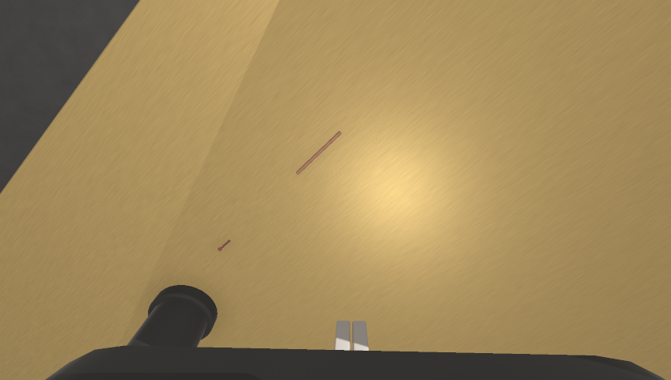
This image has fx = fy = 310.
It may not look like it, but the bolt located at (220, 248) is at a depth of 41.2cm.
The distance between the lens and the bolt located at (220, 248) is 41.2cm.
